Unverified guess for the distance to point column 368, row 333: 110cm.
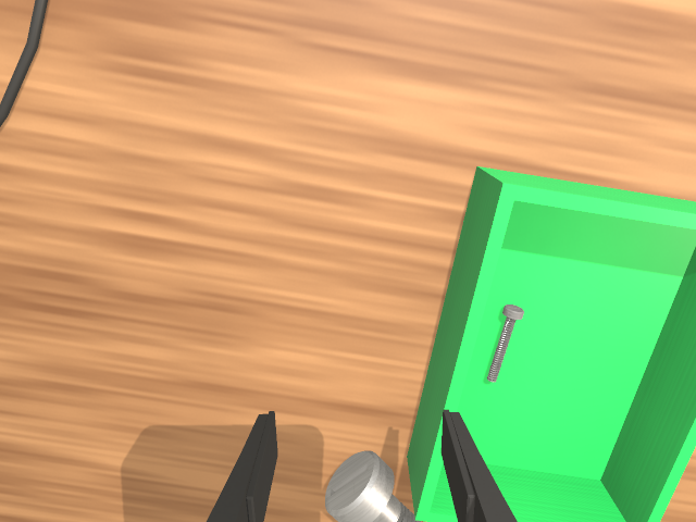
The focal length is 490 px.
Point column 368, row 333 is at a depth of 20.2cm.
